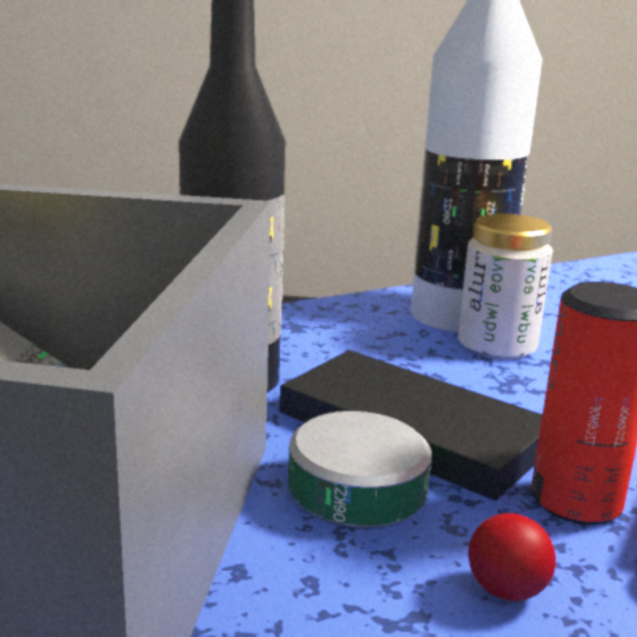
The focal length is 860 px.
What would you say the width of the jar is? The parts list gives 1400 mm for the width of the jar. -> Roughly 63 mm. The 1400 mm figure must have the wrong number or unit.
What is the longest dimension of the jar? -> Around 118 mm, longest side.
